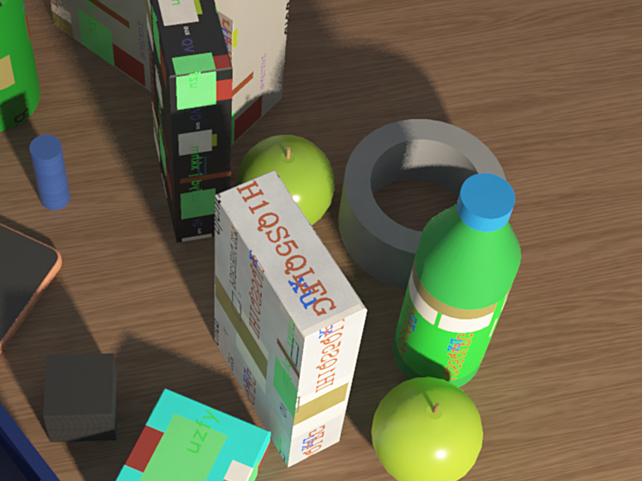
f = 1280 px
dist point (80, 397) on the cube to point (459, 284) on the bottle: 9.4 inches.
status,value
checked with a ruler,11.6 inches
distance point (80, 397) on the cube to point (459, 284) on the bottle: 11.6 inches.
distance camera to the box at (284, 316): 32.7 inches.
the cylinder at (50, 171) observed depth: 41.4 inches.
